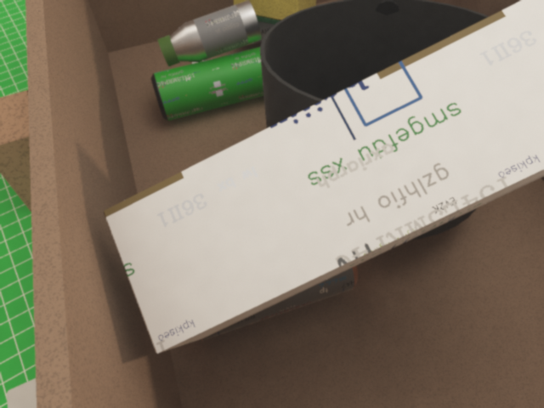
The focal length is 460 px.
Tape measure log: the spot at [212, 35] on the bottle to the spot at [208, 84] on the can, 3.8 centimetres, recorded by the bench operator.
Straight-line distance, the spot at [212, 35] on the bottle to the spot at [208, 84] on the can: 3.8 centimetres.
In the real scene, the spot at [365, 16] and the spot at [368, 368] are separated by 23.6 centimetres, point to point.
